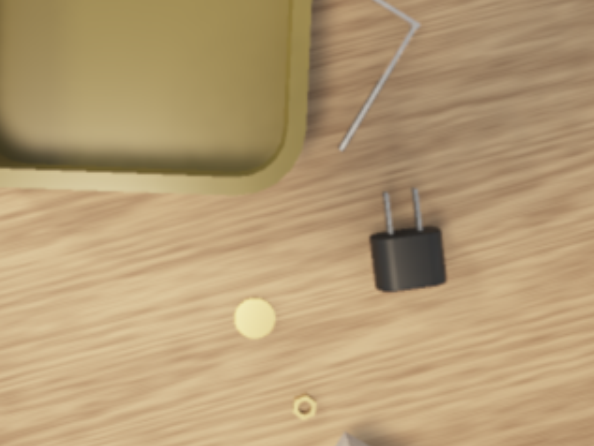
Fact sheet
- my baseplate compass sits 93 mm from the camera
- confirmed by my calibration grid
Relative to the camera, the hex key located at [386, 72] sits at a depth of 357 mm.
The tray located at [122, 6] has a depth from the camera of 347 mm.
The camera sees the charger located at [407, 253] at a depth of 349 mm.
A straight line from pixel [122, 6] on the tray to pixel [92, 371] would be 161 mm long.
